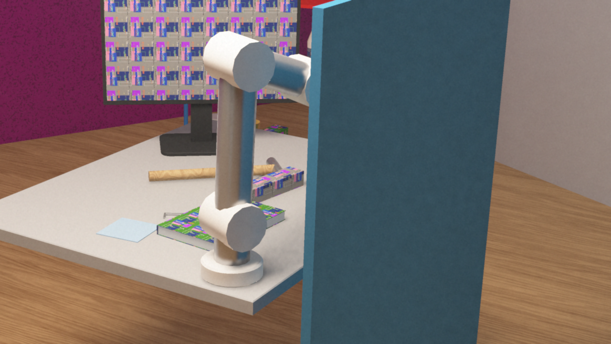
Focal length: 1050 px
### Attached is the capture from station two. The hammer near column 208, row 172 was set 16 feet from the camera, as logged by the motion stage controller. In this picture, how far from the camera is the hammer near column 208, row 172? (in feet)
16 feet.

